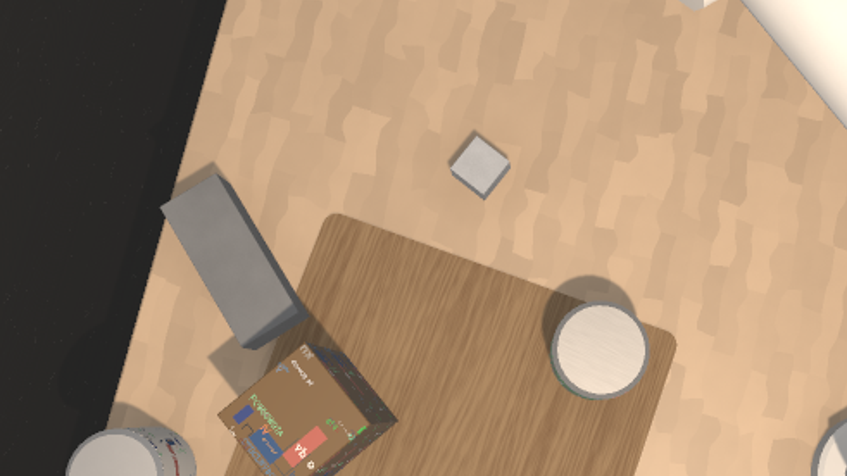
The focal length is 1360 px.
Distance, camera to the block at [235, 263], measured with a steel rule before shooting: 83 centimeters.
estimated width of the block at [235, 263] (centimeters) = 4
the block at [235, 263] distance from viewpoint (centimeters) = 83
